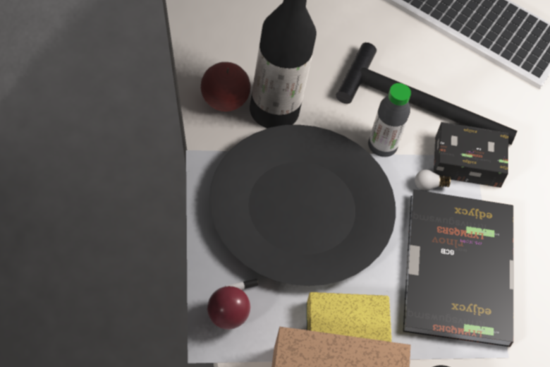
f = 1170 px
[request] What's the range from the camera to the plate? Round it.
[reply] 1.7 m
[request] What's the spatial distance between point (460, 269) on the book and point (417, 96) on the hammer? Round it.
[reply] 0.3 m
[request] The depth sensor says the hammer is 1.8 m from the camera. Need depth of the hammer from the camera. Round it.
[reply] 1.8 m
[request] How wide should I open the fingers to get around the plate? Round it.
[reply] 0.3 m
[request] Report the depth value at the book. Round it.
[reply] 1.6 m
